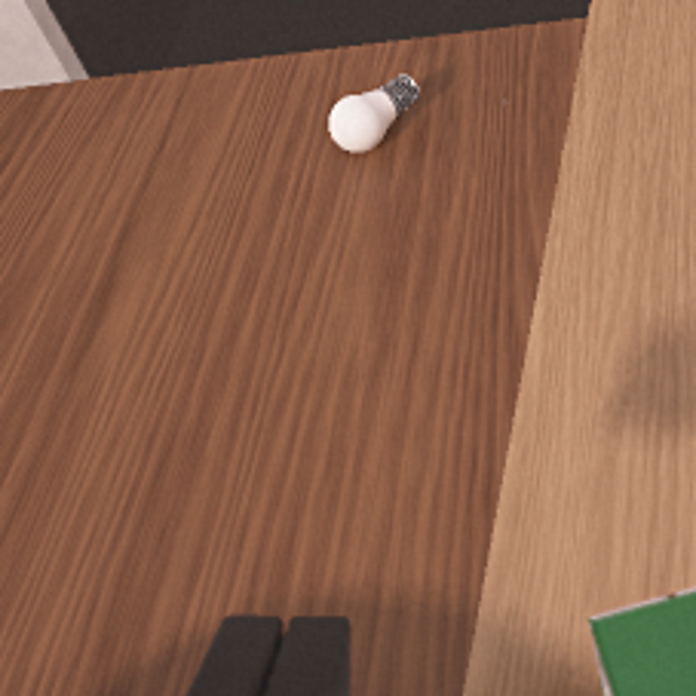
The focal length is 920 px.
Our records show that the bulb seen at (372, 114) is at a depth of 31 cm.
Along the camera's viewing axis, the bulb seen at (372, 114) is 31 cm out.
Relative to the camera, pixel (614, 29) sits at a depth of 33 cm.
